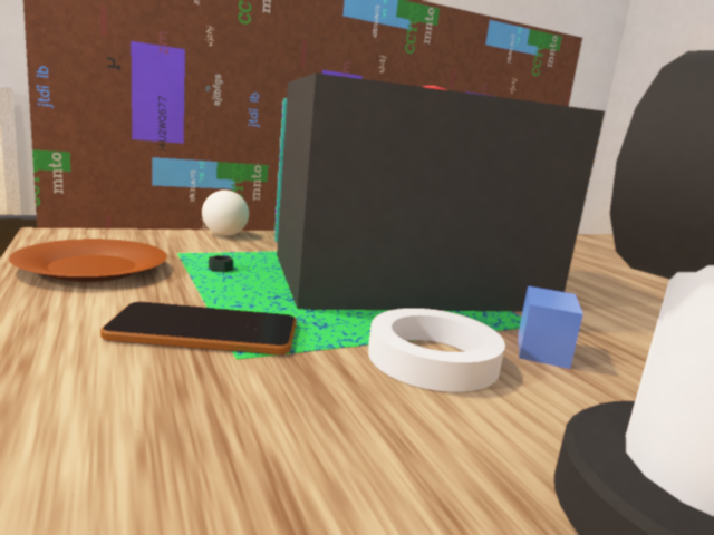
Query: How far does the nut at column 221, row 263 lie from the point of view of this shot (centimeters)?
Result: about 59.6cm
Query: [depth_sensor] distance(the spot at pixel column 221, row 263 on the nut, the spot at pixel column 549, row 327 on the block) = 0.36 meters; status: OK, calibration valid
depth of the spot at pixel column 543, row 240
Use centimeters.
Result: about 56.1cm
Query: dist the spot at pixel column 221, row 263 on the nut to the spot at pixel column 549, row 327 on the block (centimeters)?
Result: 36cm
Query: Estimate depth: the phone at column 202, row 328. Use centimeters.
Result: about 42.7cm
